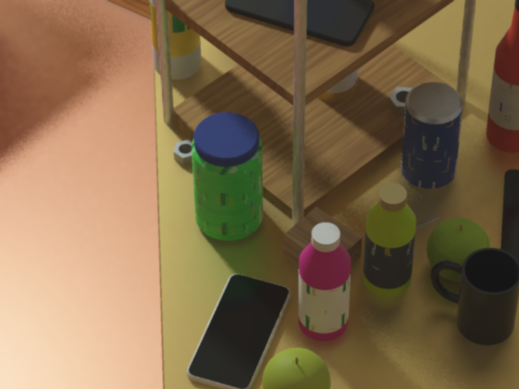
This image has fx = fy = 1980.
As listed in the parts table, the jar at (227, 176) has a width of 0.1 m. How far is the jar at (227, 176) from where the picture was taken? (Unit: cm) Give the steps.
Real size = 10.0 cm (your figure)
Opposite edges: (193, 176), (262, 176)
Size in pixels = 262 - 193 = 69 px
Distance = focal length × real size / size in pixels = 1980 × 10.0 / 69 = 287.0 cm
